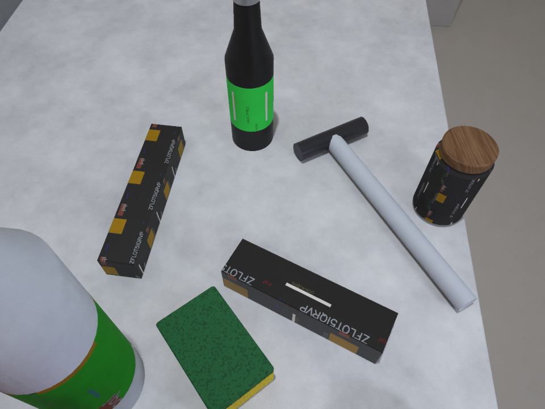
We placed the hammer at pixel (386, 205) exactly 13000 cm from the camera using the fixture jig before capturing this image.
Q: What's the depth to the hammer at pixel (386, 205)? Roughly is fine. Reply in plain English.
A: I think there's been a mix-up: it looks like 56 cm, not 13000 cm.
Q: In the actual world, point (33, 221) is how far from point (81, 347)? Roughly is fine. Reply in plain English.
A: Roughly 32 cm in a straight line.
